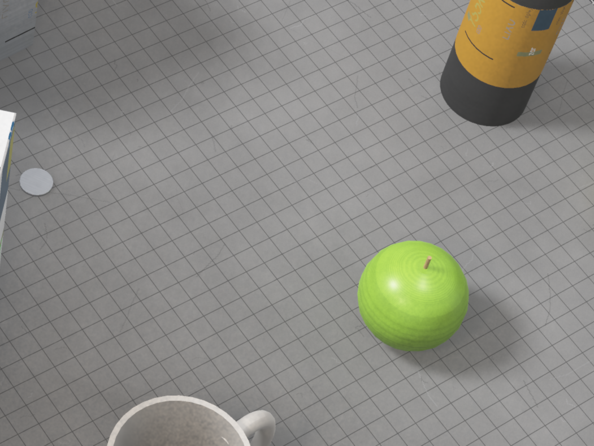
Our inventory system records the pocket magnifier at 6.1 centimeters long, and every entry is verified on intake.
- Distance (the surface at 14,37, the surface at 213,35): 13.6 centimeters
